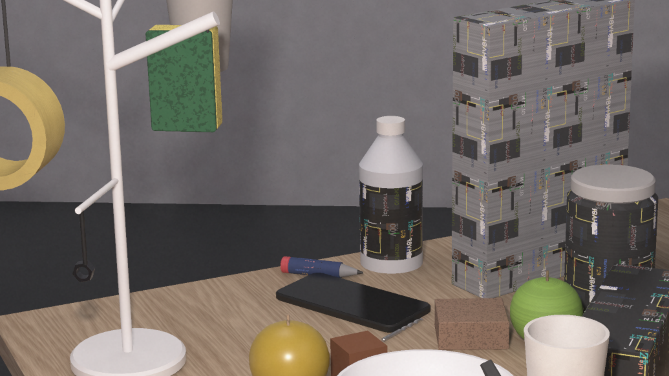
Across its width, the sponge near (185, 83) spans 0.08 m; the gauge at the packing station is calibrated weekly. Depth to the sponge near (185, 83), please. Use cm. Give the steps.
True span = 8.0 cm (given)
Endpoints: (148, 82), (219, 79)
Apparent span = √((219 − 148)² + (82 − 79)²) = 71 px
Focal length ≈ 1500 px
Depth = focal length × true span / apparent span = 1500 × 8.0 / 71 = 169.0 cm
